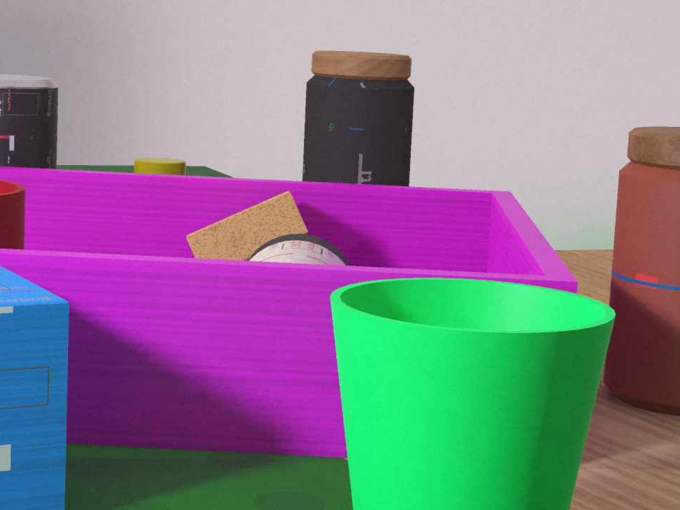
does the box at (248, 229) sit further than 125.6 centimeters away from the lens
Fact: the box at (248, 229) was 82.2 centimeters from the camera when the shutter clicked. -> nope
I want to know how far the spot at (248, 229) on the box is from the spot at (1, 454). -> 31.1 centimeters
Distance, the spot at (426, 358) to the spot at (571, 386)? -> 4.6 centimeters
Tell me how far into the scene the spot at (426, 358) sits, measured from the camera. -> 46.5 centimeters
